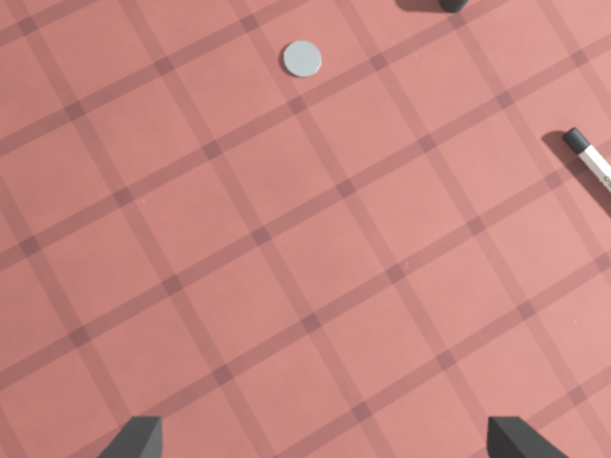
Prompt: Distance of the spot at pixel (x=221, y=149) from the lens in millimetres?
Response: The depth at the spot at pixel (x=221, y=149) is 380 mm.

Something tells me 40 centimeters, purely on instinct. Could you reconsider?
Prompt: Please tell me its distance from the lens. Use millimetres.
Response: The distance between the lens and the spot at pixel (x=221, y=149) is 380 mm.

